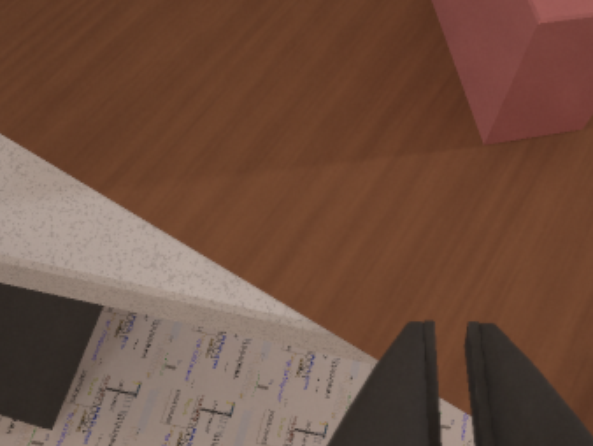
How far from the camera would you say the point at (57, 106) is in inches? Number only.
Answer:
9
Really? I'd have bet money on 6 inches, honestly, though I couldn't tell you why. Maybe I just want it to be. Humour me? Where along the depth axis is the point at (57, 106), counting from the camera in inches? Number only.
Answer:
9
